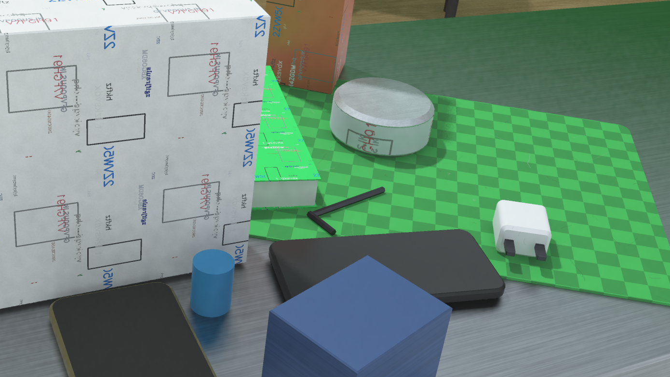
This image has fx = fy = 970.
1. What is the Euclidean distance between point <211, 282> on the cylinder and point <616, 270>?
About 29.8 centimetres
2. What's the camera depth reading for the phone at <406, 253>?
About 66.5 centimetres
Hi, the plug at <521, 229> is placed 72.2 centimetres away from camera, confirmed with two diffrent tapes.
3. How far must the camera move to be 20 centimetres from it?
52.2 centimetres
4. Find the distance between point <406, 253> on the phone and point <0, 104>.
About 30.4 centimetres
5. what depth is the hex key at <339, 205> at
About 75.5 centimetres
